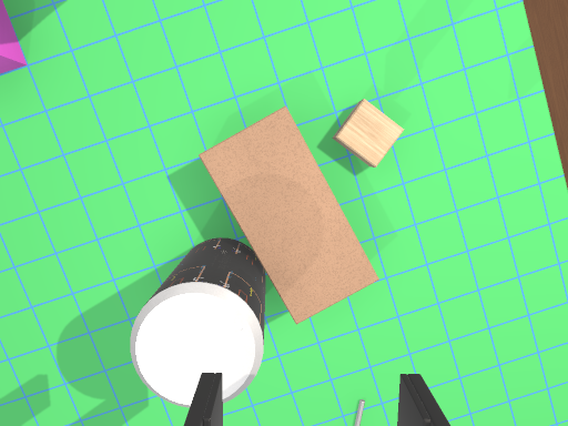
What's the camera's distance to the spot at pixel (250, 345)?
21 cm.

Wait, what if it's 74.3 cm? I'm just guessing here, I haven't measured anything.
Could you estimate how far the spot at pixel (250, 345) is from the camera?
21 cm.

